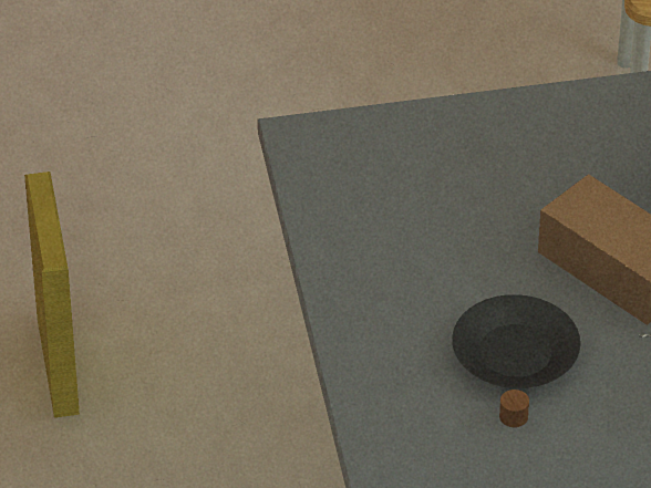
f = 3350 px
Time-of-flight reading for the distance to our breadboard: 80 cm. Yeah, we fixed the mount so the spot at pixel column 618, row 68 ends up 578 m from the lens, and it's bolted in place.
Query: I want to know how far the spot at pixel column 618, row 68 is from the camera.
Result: It looks closer to 578 cm, so I'd double-check that 578 m.
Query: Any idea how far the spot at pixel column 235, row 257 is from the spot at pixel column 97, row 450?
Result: around 47 cm
